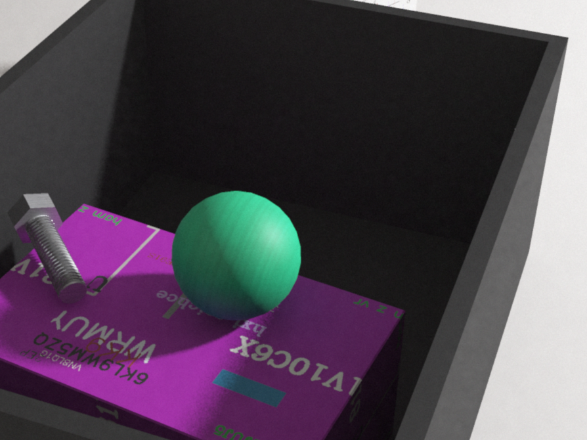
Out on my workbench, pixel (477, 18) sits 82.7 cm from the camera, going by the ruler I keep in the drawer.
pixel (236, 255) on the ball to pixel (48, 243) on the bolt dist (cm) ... 9.3
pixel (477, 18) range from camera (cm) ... 82.7
